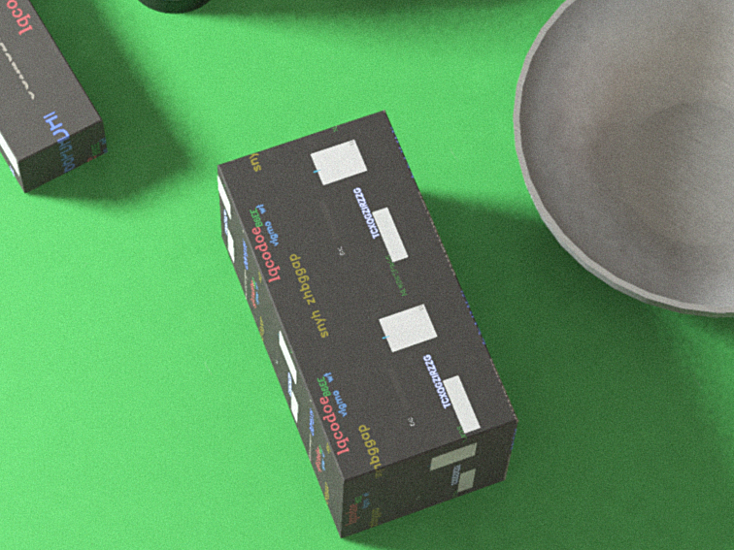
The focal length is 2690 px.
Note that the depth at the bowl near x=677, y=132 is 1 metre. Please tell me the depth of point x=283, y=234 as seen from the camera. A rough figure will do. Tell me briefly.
0.9 metres.
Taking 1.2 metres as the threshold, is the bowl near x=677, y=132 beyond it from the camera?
Nope.
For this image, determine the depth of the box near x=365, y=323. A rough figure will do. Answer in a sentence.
The depth is 0.9 metres.
